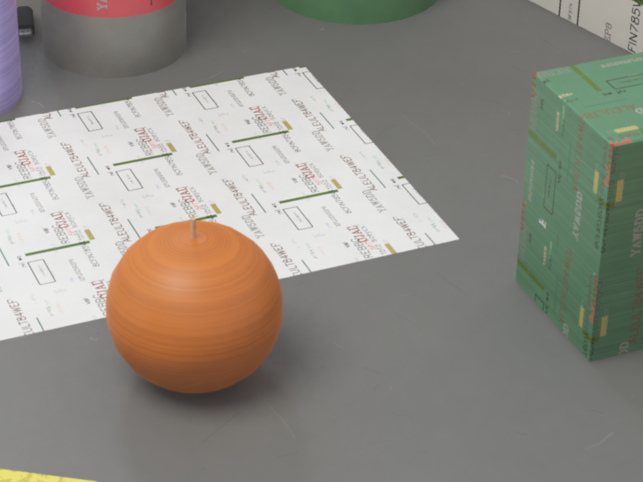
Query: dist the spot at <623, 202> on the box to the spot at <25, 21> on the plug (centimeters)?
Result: 47
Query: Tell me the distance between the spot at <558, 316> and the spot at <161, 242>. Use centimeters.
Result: 20.6
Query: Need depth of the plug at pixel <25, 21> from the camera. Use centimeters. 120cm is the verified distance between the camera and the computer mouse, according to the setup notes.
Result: 123.5
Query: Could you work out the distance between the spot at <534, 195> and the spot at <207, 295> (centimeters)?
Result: 18.5
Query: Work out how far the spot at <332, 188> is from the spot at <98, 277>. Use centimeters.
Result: 15
